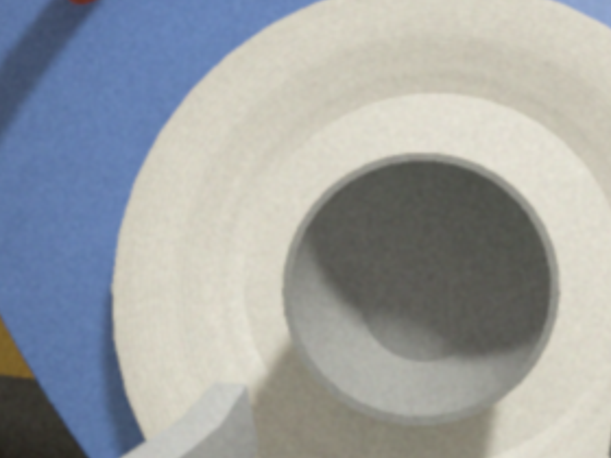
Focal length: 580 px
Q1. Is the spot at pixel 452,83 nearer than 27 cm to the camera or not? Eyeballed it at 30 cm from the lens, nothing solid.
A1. Yes.

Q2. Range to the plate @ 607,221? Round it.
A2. I'd estimate 20 cm.

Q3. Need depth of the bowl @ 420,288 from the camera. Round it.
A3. 21 cm from the camera.

